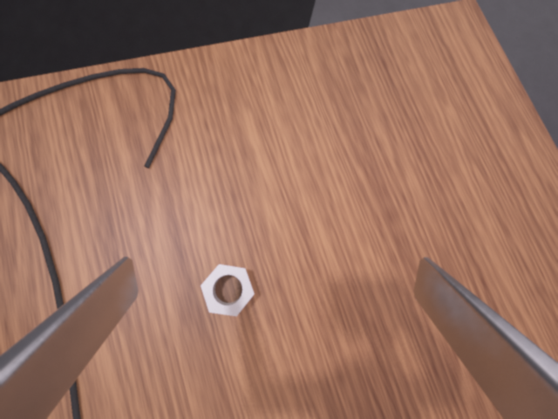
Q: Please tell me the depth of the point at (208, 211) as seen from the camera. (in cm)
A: about 21.8 cm
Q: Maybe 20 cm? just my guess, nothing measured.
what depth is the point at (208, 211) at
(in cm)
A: about 21.8 cm
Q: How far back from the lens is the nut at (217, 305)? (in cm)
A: about 18.8 cm
